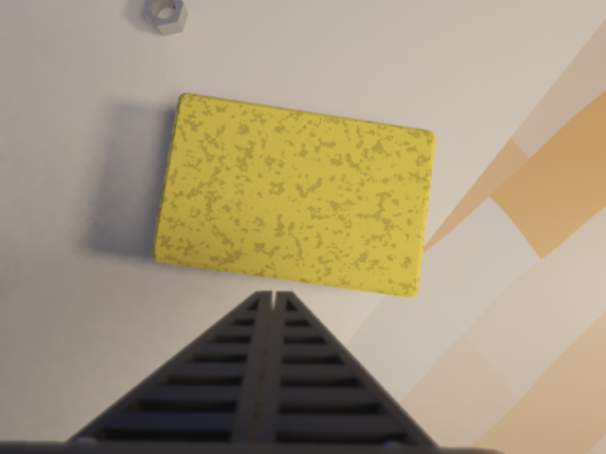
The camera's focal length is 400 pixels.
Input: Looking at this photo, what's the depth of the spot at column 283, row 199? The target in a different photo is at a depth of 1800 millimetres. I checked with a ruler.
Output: About 153 millimetres.
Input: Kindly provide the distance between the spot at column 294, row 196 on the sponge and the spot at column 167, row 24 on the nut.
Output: About 99 millimetres.
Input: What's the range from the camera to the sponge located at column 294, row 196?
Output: About 154 millimetres.
